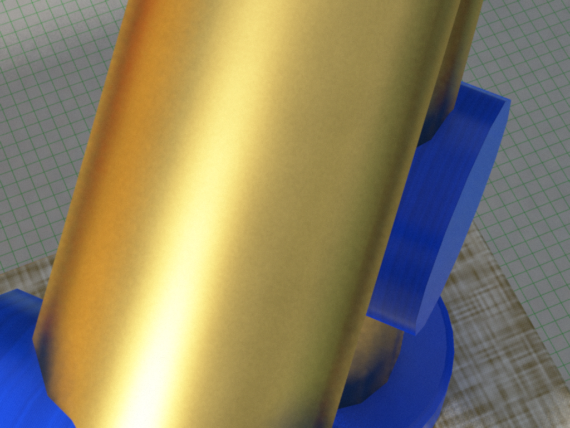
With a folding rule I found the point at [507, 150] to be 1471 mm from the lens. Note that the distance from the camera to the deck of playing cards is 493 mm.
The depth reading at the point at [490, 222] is 1432 mm.
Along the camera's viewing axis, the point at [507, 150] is 1471 mm out.
